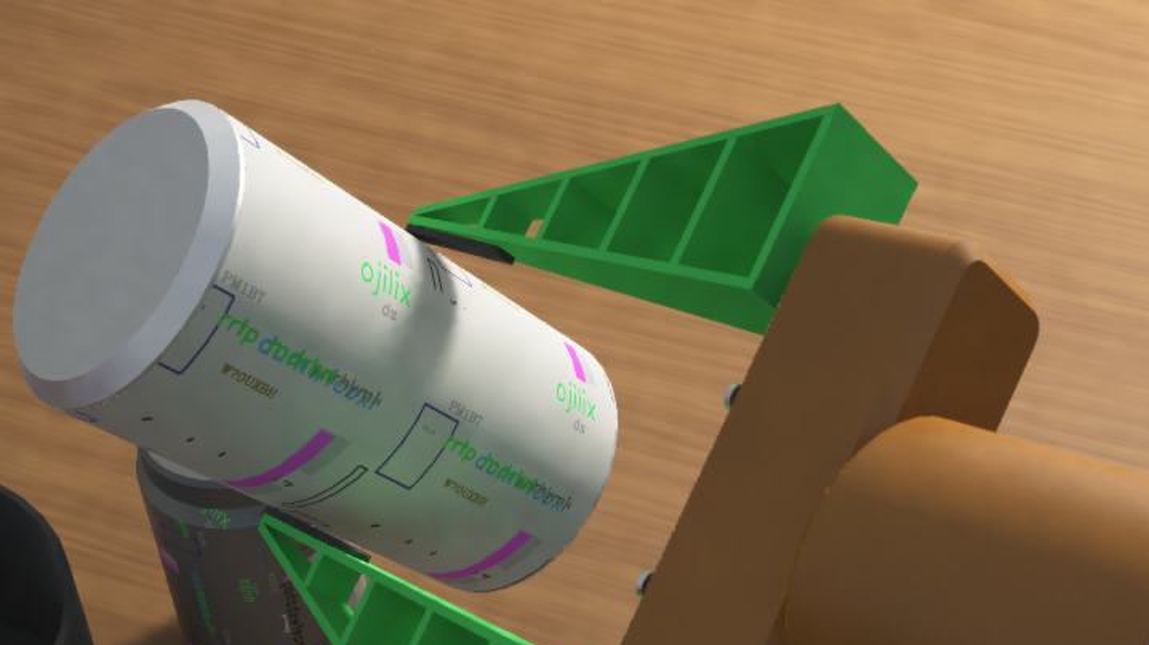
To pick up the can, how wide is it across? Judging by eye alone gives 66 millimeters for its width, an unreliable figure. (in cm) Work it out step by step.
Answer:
Distance from the camera ≈ 34.5 cm
Endpoints: (234, 489), (404, 231)
Span in pixels = √((404 - 234)² + (489 - 231)²) = 309 px
Focal length ≈ 1680 px
Real span = distance from the camera × span in pixels / focal length = 34.5 × 309 / 1680 = 6.3 cm
